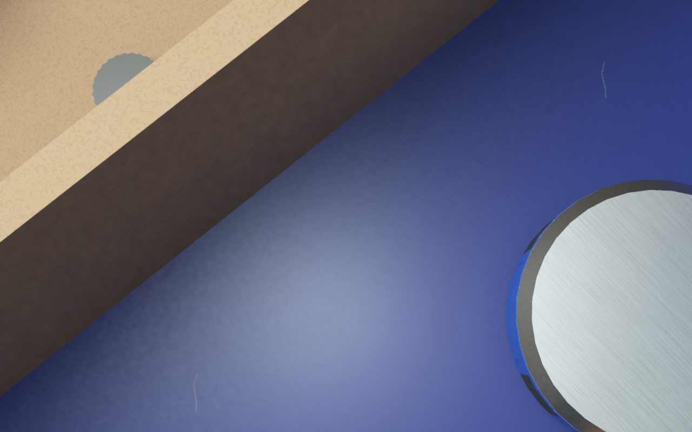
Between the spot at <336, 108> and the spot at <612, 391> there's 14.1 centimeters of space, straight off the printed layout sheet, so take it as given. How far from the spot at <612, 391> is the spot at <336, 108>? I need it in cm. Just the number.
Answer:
14.1
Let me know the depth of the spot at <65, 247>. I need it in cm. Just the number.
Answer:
26.9
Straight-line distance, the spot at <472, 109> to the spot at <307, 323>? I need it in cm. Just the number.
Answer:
10.8
